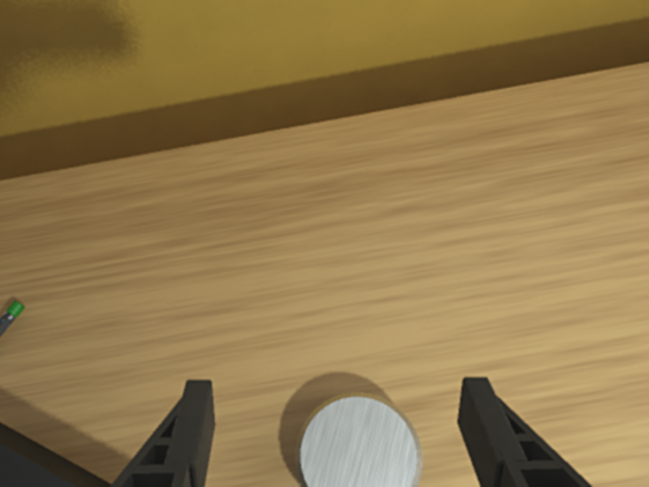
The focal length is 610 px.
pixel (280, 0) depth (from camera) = 65.2cm.
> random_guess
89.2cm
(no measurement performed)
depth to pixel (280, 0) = 65.2cm.
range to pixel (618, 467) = 42.9cm.
